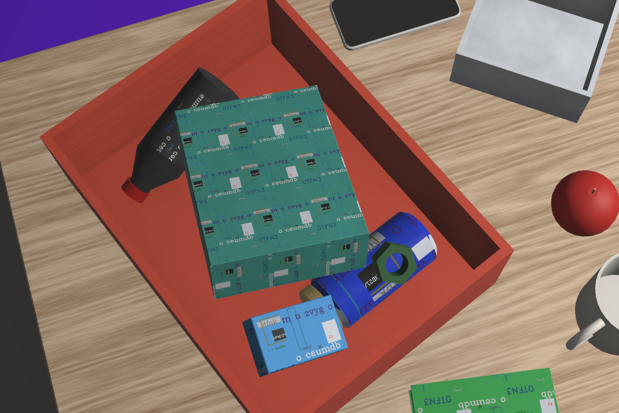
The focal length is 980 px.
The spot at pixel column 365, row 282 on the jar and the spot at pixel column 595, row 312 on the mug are 0.235 meters apart.
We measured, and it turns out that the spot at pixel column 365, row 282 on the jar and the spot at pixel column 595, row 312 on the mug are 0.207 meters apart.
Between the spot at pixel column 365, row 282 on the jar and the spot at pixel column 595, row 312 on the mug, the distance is 0.207 meters.
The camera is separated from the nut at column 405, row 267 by 0.893 meters.
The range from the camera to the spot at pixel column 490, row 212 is 0.979 meters.
